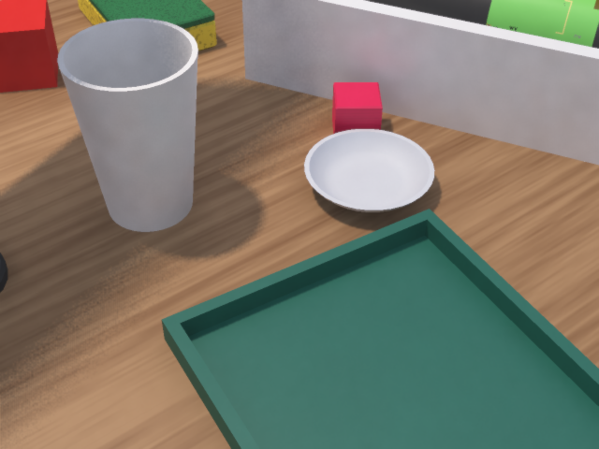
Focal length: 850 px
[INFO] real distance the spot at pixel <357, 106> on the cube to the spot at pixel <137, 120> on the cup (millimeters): 164
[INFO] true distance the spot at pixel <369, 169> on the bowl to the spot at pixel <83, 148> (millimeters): 189
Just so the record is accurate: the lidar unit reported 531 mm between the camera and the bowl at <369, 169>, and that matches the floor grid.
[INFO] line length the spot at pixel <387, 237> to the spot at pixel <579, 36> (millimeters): 228
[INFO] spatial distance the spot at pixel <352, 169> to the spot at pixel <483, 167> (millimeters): 85
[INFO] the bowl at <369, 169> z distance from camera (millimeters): 531
